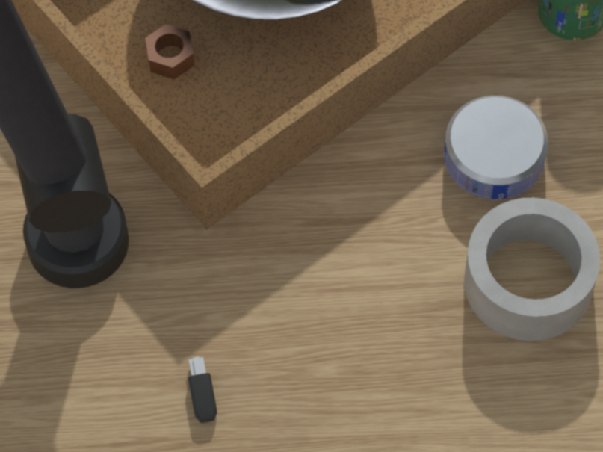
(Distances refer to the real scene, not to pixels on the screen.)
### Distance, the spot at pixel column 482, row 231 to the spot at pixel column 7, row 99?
approx. 0.42 m

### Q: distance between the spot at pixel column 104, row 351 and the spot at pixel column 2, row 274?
approx. 0.11 m

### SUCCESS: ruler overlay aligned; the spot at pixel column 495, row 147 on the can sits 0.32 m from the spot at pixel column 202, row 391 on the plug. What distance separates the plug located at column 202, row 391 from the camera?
approx. 1.62 m

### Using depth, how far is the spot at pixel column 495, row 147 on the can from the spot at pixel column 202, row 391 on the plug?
0.32 m

